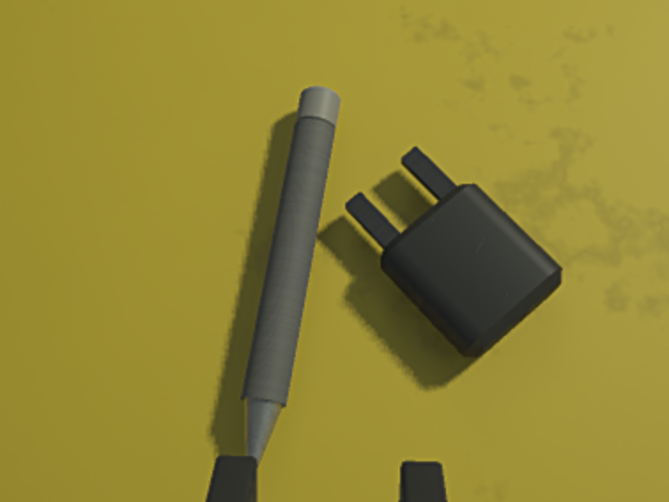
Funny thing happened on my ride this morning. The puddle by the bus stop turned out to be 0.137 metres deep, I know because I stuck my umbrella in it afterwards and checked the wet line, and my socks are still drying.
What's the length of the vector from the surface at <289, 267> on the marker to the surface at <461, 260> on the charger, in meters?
Approx. 0.048 metres
